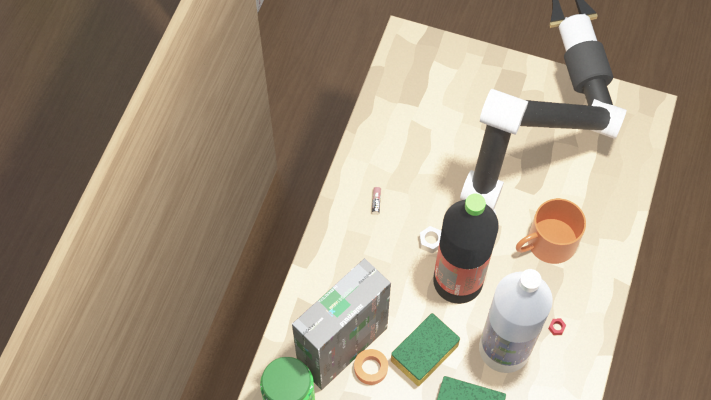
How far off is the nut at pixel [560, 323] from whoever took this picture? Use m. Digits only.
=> 1.91
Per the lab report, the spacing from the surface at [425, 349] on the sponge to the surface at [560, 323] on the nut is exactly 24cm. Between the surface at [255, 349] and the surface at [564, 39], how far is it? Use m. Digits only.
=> 1.18
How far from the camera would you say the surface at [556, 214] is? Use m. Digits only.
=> 1.95
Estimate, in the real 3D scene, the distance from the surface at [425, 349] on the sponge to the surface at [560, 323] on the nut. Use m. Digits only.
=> 0.24
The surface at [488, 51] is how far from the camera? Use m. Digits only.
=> 2.13
